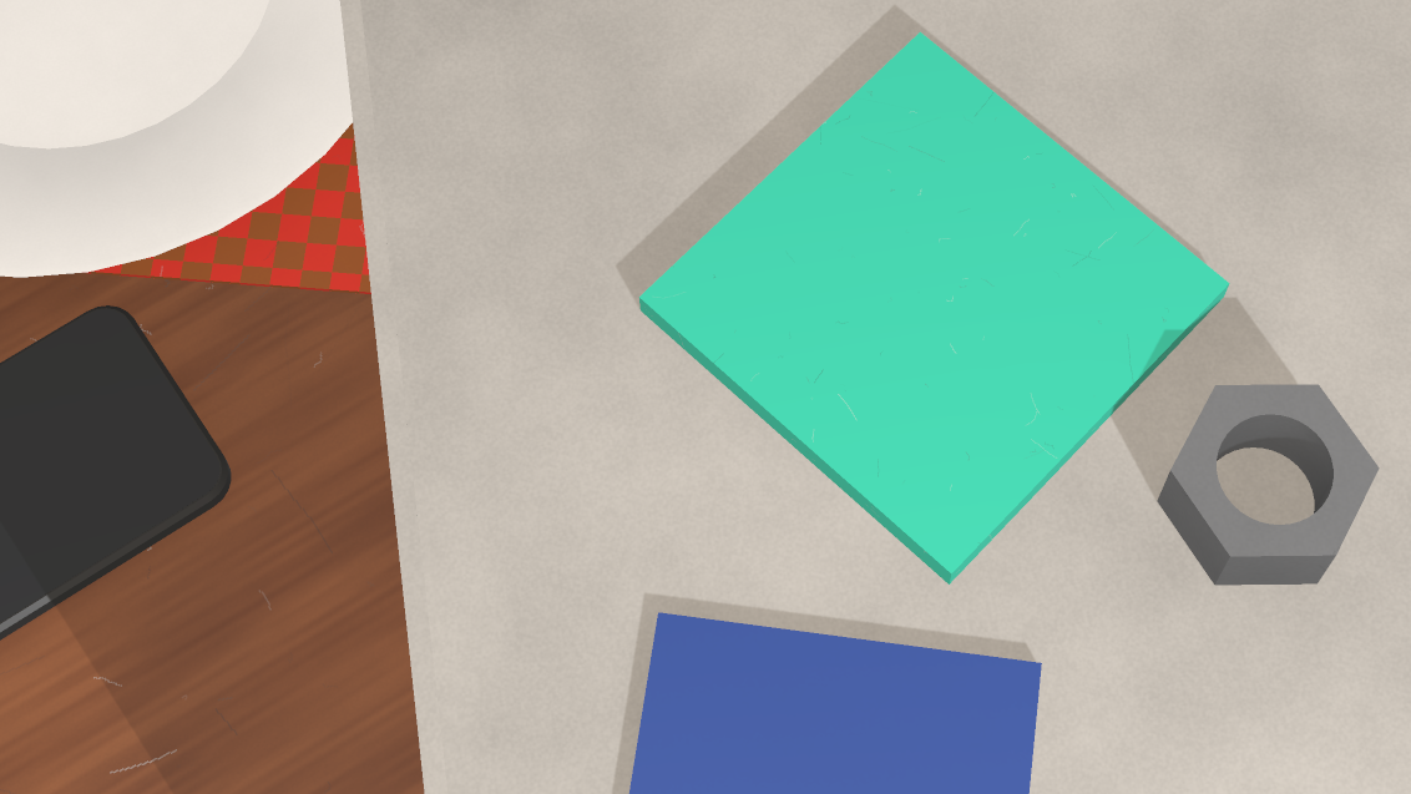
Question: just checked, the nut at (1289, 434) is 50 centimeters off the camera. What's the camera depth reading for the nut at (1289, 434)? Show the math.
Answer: Depth = 50.0 cm (your figure)
No estimate is needed, so the answer is 50.0 cm.
